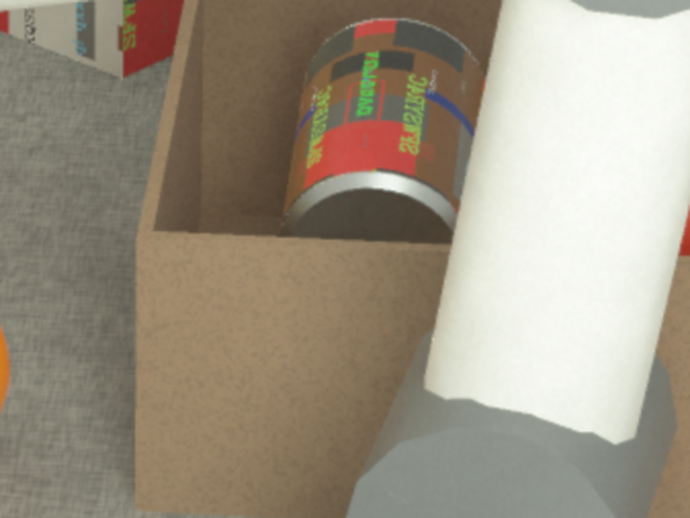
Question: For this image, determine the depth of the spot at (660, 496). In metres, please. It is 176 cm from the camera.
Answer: 1.76

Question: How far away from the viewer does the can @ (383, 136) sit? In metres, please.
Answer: 1.75

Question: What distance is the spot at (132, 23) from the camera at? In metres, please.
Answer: 2.12

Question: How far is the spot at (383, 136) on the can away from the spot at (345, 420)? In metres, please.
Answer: 0.11

